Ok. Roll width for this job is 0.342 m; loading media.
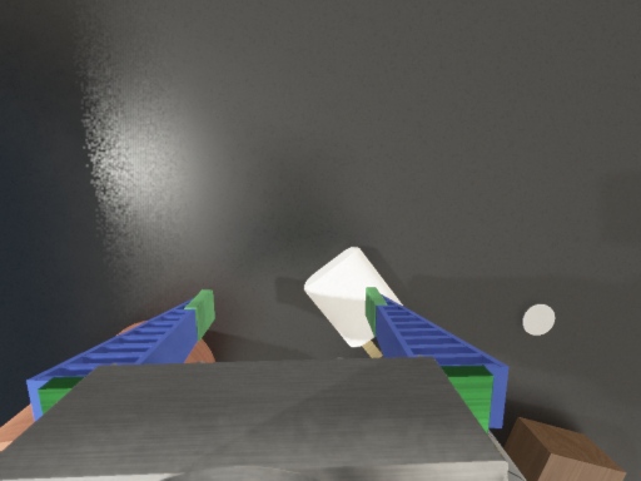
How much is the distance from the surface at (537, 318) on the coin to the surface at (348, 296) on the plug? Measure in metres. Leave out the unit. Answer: 0.128
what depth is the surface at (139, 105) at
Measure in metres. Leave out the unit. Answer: 0.177
